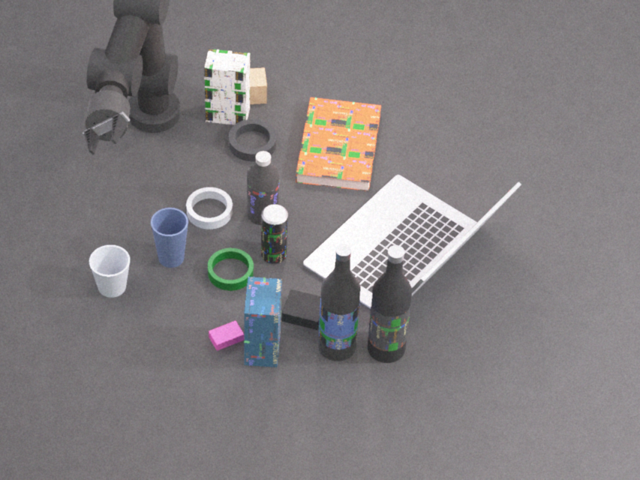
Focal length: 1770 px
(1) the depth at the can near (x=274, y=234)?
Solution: About 11.7 feet
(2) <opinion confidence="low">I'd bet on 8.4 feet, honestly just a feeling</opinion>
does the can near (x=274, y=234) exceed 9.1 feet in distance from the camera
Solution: Yes
